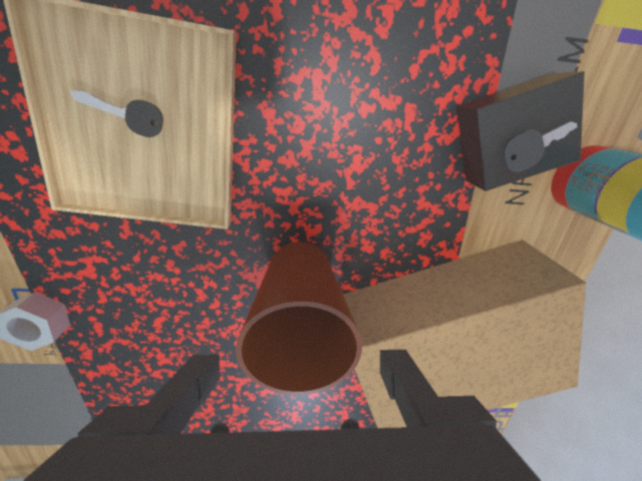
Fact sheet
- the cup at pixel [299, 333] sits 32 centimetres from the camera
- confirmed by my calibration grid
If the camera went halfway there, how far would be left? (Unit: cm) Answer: 16
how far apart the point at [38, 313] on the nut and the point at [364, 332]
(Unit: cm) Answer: 35.2
